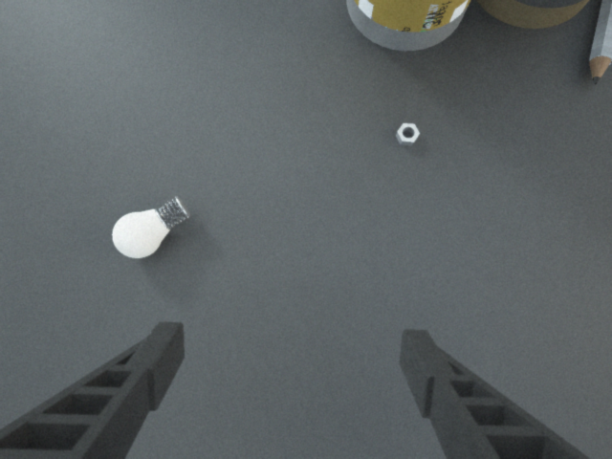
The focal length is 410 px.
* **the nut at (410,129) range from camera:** 20.6 centimeters
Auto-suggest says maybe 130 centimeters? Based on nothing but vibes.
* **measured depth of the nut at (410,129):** 20.6 centimeters
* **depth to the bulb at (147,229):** 18.4 centimeters
